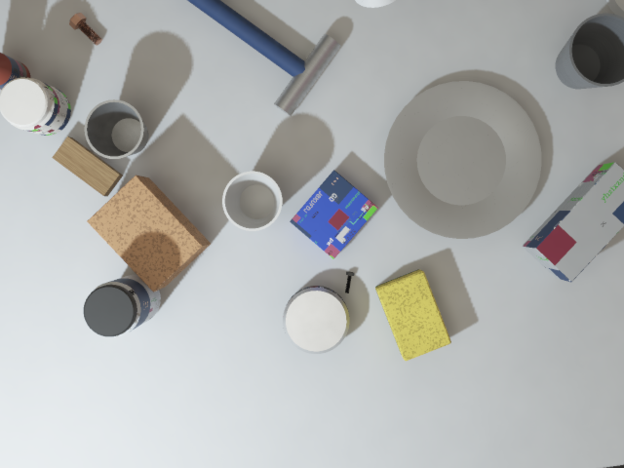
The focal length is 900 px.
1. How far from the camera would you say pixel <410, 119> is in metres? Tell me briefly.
About 1.15 m.
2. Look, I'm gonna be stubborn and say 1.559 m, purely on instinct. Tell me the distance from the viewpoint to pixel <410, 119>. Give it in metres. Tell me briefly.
1.15 m.
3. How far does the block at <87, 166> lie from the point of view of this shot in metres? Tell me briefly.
Depth: 1.147 m.
